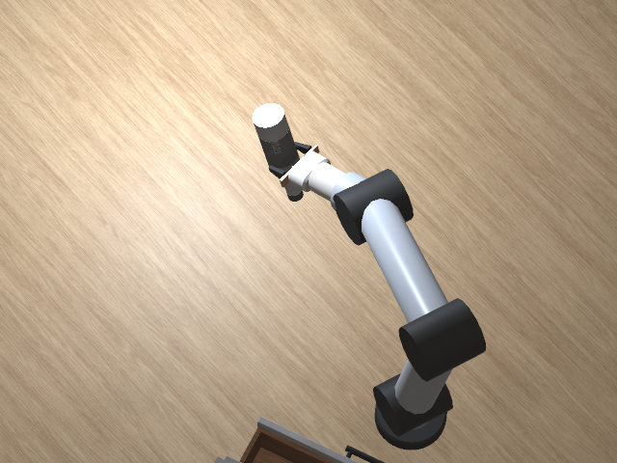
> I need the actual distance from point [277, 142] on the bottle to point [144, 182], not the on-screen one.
0.39m
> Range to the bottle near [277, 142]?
4.45m
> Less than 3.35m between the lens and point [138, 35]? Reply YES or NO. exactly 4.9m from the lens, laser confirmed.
NO
